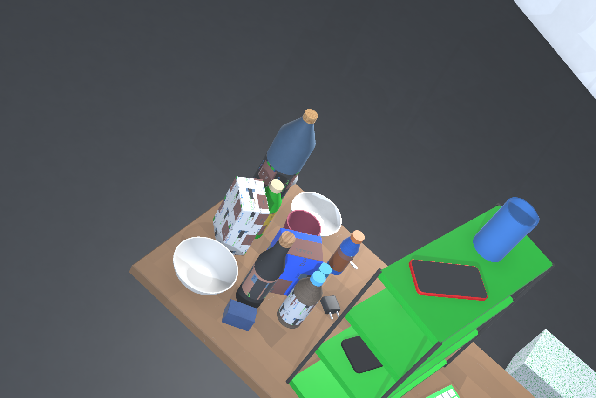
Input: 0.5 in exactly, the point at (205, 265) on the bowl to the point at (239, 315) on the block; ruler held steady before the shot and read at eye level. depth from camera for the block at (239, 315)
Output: 5.8 feet.
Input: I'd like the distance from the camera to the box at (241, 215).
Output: 5.9 feet.
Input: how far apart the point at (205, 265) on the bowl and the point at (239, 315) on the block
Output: I think there's been a mix-up: it looks like 0.5 feet, not 0.5 in.
